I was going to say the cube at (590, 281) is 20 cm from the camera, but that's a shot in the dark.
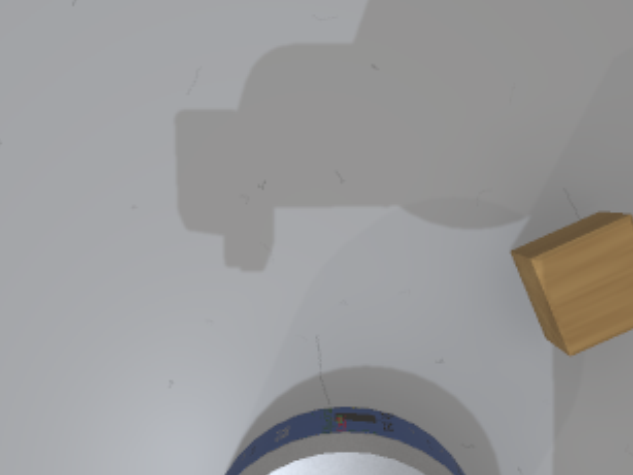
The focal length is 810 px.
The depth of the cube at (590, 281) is 21.2 cm.
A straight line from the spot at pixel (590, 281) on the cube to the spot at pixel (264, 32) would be 11.6 cm long.
